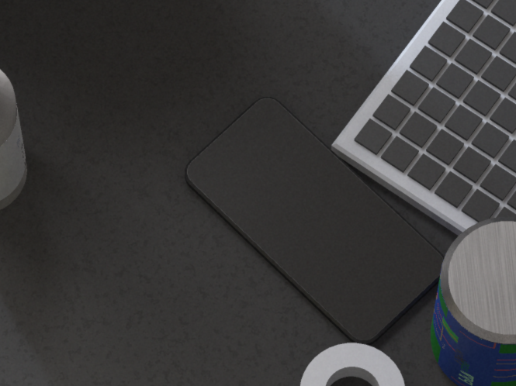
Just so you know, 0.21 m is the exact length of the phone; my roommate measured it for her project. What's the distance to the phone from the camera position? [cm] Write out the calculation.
Physical span = 21.0 cm (given)
Edge pixels: (222, 131), (409, 310)
Apparent span = sqrt((409 - 222)^2 + (310 - 131)^2) = 259 px
Focal length: about 3350 px
Distance from the camera = focal length * physical span / apparent span = 3350 * 21.0 / 259 = 271.6 cm
